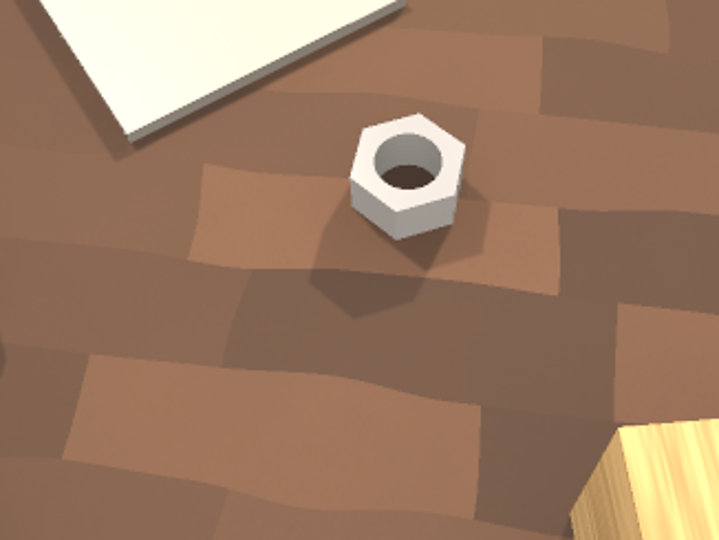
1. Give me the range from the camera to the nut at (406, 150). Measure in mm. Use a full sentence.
The camera sees the nut at (406, 150) at a depth of 183mm.
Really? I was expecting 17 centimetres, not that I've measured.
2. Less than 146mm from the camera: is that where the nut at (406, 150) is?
no
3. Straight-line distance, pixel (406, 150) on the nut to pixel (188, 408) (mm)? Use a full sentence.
From pixel (406, 150) on the nut to pixel (188, 408) it is 62mm.
